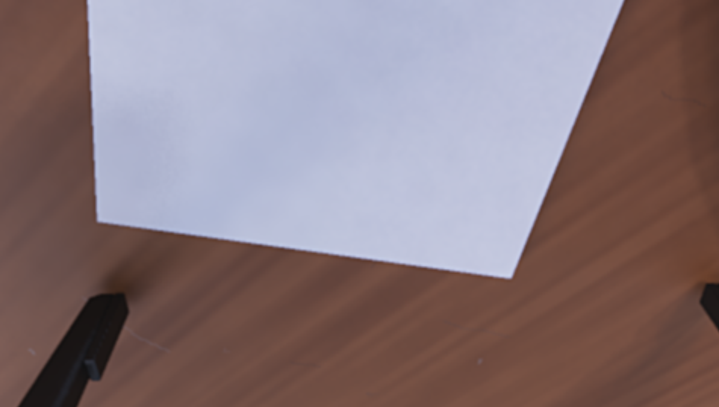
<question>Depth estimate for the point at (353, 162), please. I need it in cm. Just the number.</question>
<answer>9.9</answer>
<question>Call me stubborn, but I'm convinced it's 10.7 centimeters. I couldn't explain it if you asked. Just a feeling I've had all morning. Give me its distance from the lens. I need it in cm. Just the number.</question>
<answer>9.9</answer>
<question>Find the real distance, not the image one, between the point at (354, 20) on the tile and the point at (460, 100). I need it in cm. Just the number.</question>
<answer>2</answer>
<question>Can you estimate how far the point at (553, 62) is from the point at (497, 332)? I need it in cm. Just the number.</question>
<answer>5.6</answer>
